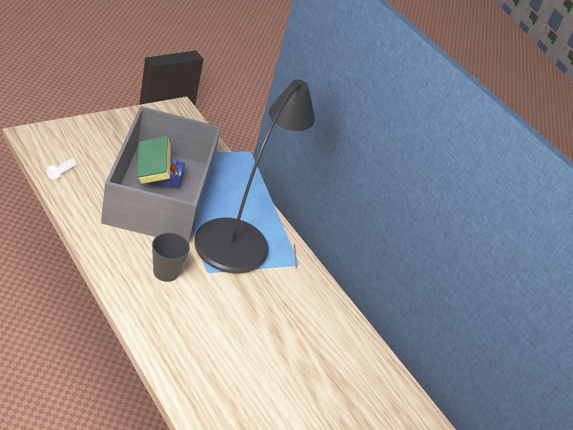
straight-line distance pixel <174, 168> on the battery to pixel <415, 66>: 61 cm.
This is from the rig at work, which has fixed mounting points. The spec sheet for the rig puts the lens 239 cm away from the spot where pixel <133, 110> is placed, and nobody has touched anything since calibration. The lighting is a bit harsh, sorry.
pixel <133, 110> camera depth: 239 cm.
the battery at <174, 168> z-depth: 210 cm.
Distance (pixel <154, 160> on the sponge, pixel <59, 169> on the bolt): 25 cm.
